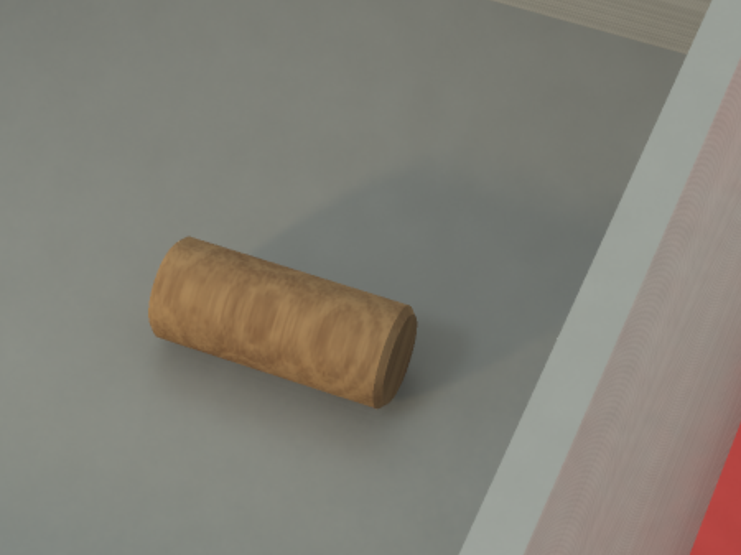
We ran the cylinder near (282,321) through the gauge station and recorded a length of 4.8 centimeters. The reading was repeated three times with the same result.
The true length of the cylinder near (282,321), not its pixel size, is 4.8 centimeters.
